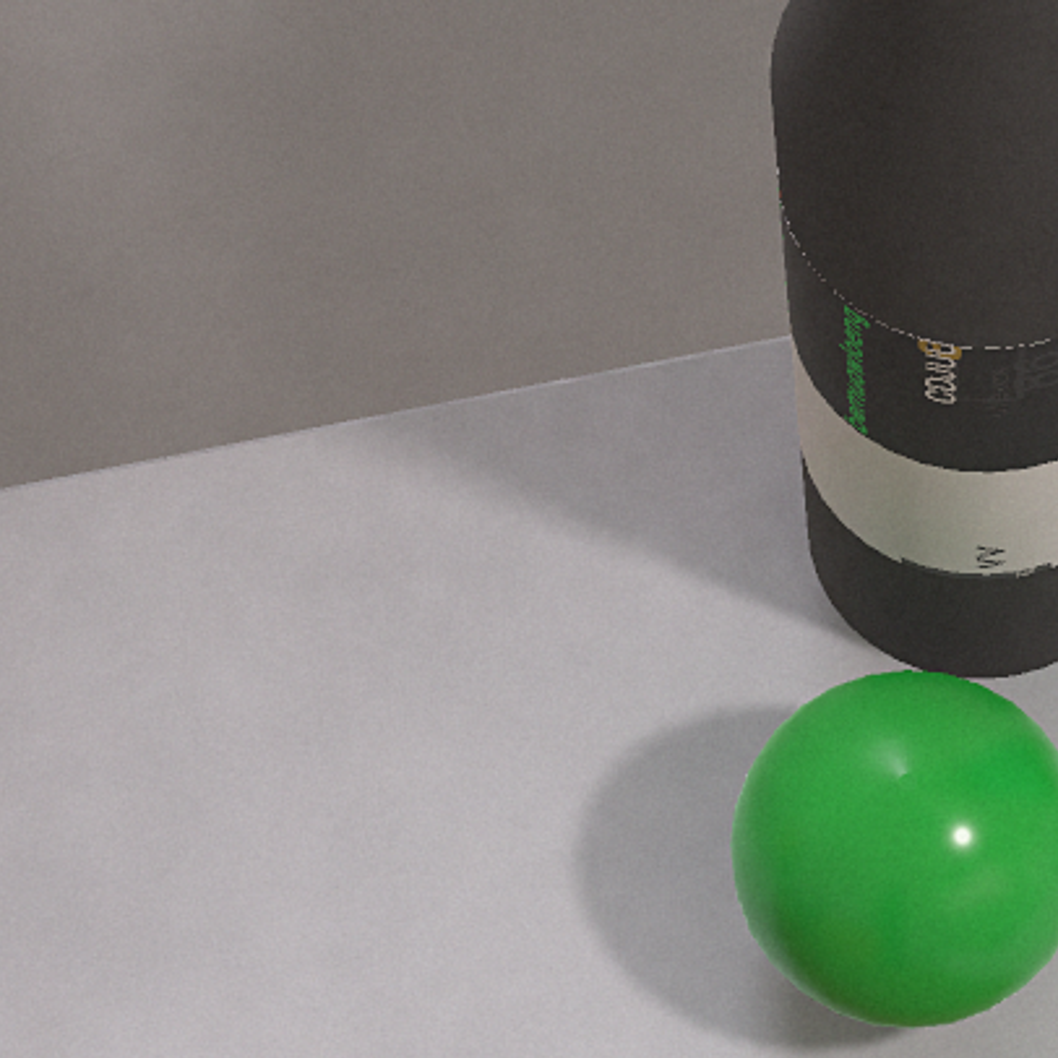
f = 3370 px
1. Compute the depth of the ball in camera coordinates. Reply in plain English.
It's roughly 50.7 cm from the lens.
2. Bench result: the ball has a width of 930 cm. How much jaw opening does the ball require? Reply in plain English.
I think there's been a mix-up: it looks like 5.5 cm, not 930 cm.
